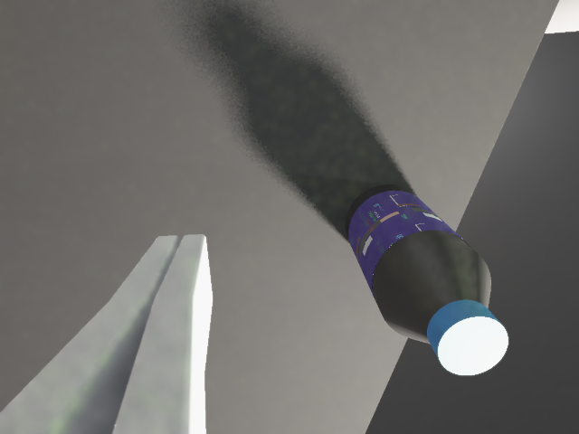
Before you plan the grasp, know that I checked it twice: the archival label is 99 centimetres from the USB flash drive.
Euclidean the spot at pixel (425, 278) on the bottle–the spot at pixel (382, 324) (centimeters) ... 15.7
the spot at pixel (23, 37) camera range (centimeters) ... 25.8
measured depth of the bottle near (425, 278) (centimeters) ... 20
